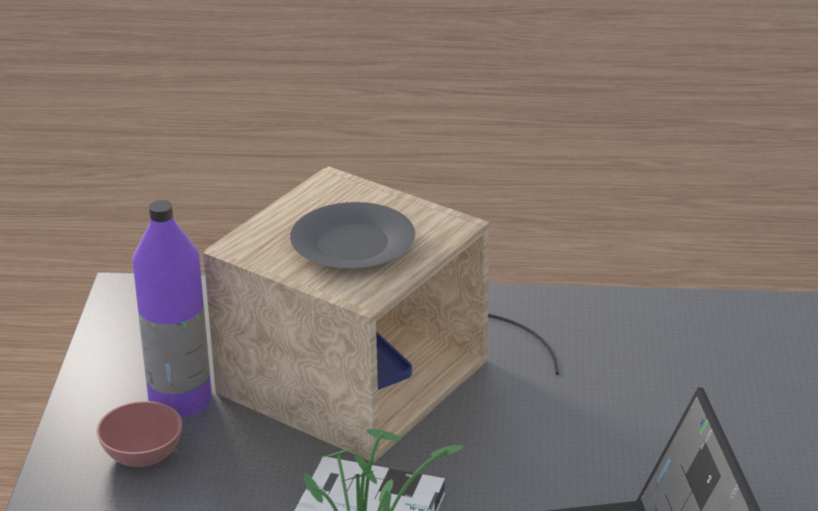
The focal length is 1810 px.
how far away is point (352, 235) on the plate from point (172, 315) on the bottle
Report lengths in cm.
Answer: 26
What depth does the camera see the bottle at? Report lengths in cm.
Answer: 238
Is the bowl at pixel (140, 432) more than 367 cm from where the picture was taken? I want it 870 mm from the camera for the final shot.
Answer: No
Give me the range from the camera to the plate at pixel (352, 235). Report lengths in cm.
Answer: 242
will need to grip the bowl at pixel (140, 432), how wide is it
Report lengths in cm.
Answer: 11
